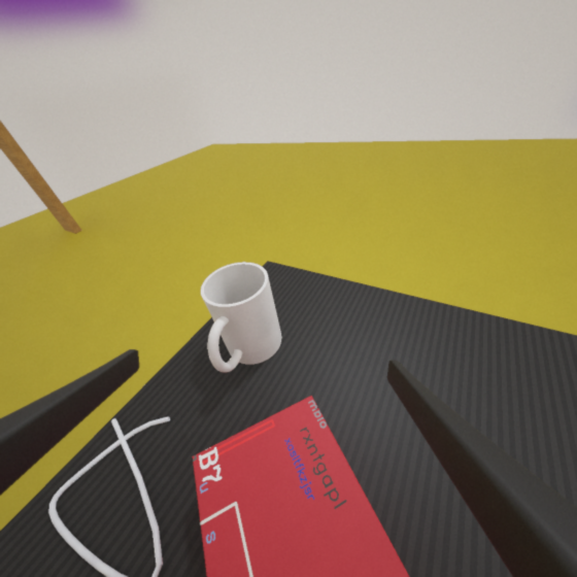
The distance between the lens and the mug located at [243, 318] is 10 inches.
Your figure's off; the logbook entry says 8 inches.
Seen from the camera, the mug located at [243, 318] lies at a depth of 8 inches.
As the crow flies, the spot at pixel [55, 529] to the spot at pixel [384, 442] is 9 inches.
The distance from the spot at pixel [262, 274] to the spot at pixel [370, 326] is 5 inches.
